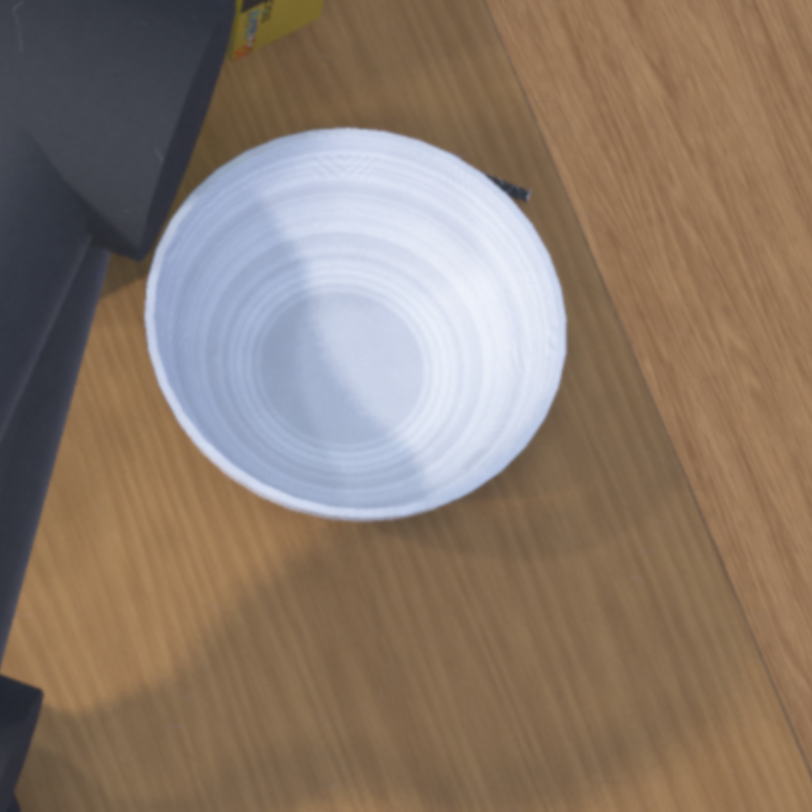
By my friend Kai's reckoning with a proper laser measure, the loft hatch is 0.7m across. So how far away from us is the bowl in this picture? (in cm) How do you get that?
Actual size ≈ 14.7 cm
Edge pixels: (209, 178), (501, 470)
Size in pixels = sqrt((501 - 209)^2 + (470 - 178)^2) = 413 px
Focal length ≈ 3430 px
Depth = focal length * actual size / size in pixels = 3430 * 14.7 / 413 = 122.1 cm
